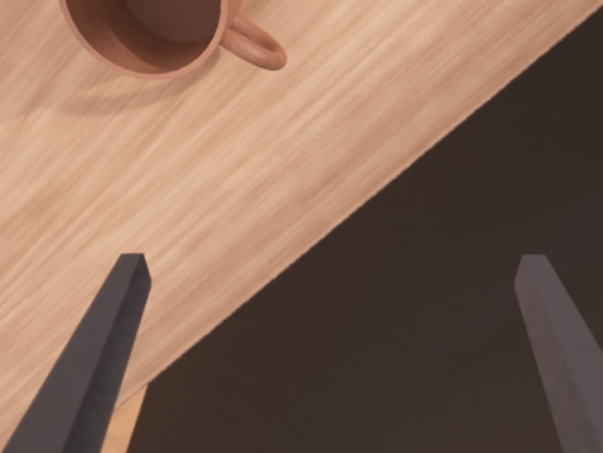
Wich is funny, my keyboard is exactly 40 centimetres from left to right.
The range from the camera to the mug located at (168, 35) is 36 centimetres.
